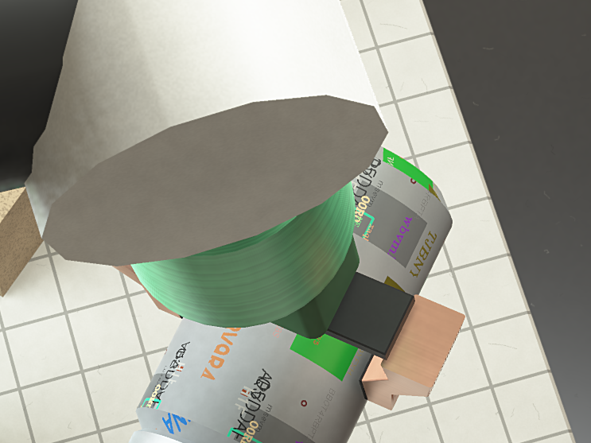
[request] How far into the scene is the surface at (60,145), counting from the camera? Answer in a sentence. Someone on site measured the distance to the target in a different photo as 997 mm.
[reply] The surface at (60,145) has a depth from the camera of 522 mm.
